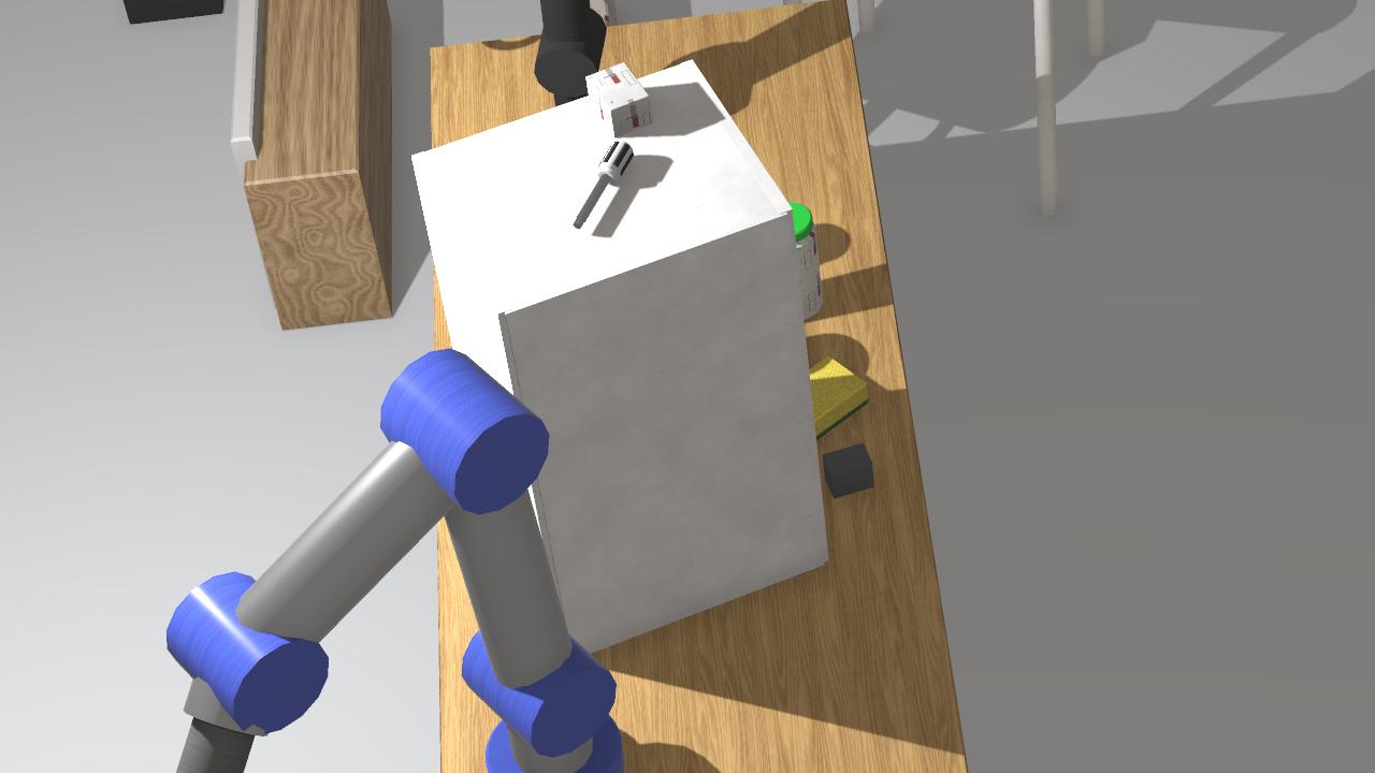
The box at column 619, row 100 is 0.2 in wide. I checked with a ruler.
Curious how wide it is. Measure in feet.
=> About 0.2 feet, going by the photo. Is 0.2 in a typo?
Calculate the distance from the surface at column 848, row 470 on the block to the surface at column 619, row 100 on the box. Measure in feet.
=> 1.8 feet.
